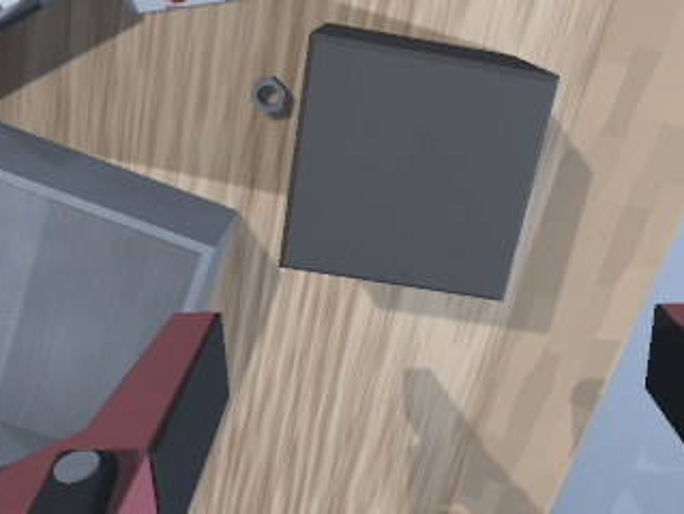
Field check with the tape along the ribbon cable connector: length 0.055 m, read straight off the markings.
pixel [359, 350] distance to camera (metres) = 0.227
